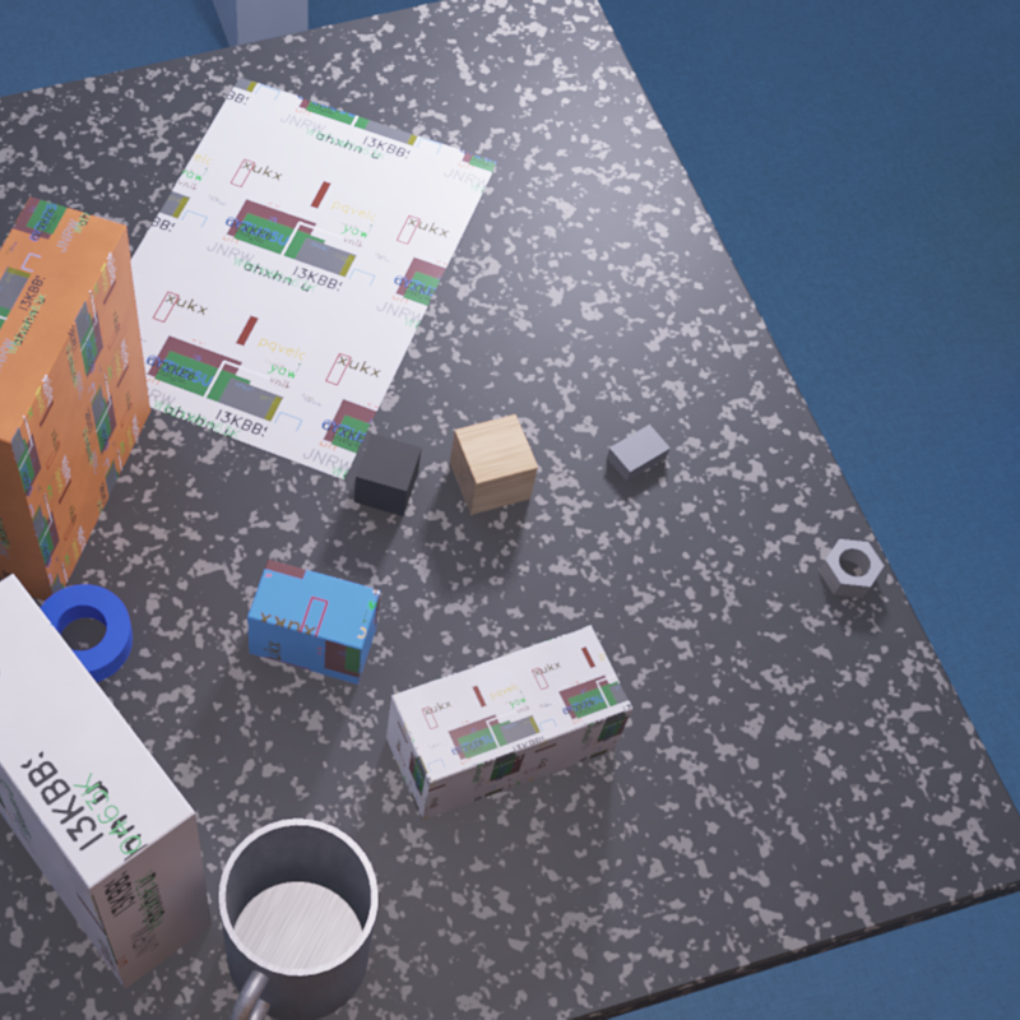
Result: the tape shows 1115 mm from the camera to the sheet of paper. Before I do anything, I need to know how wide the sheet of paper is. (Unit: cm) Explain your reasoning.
Depth: about 111.5 cm (as stated)
Opposite edges: (164, 207), (415, 328)
Size in the image = sqrt((415 - 164)^2 + (328 - 207)^2) = 279 px
Focal length: about 1720 px
Real size = depth * size in the image / focal length = 111.5 * 279 / 1720 = 18.1 cm
